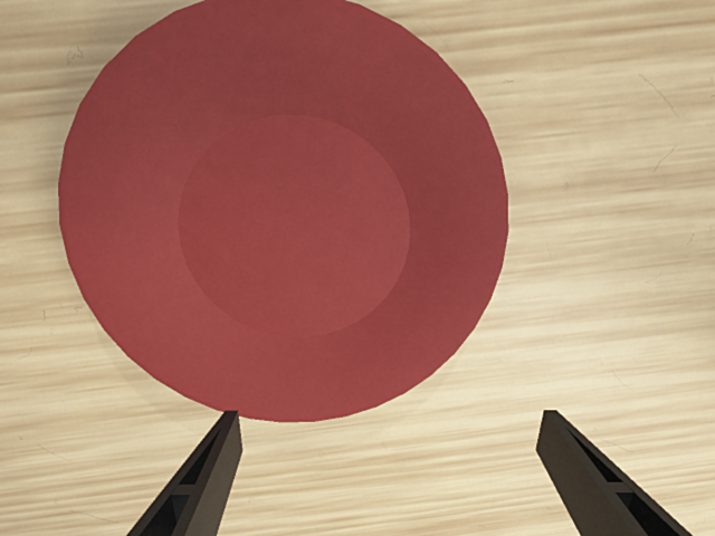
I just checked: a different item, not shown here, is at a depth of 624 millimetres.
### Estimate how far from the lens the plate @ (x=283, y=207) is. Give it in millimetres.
182 millimetres

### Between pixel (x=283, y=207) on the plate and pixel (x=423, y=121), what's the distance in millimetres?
72 millimetres

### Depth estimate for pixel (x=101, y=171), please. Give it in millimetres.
160 millimetres

